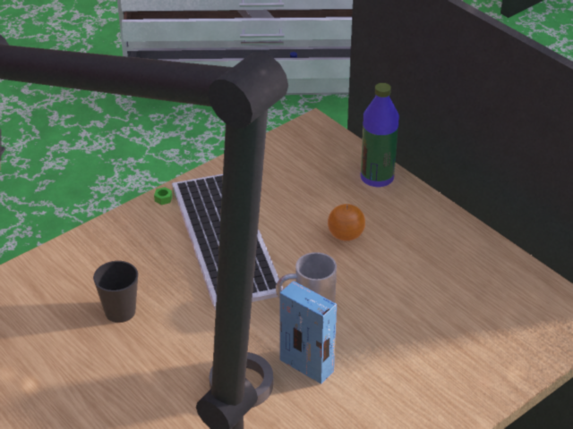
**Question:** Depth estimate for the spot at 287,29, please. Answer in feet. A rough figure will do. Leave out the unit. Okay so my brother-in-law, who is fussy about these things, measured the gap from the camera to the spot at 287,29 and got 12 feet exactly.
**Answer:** 12

